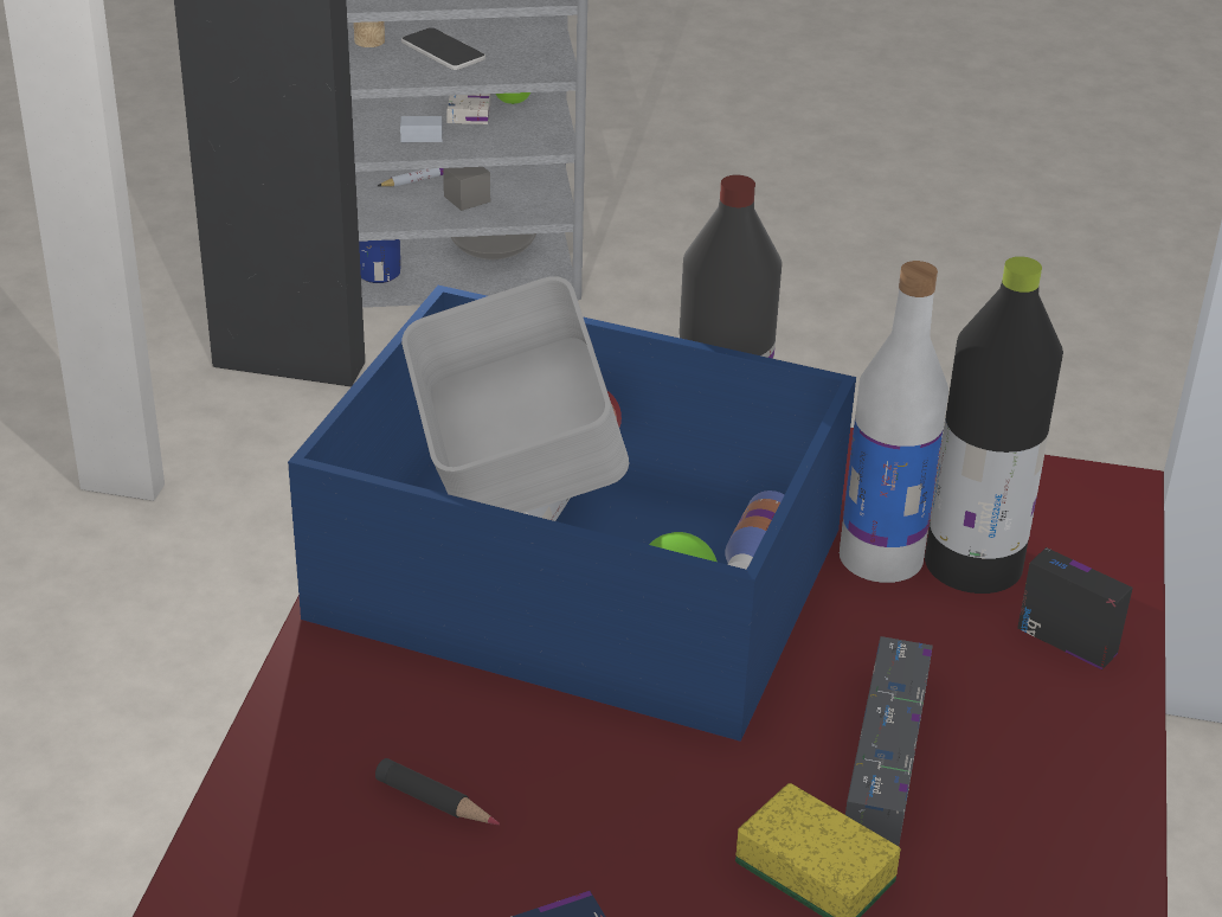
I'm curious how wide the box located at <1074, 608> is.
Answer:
9cm
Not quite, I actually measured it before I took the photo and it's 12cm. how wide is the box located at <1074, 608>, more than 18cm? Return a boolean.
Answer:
False
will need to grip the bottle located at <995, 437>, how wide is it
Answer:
12cm
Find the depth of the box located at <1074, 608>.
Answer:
240cm
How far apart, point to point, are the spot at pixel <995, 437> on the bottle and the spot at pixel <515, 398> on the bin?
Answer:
57cm
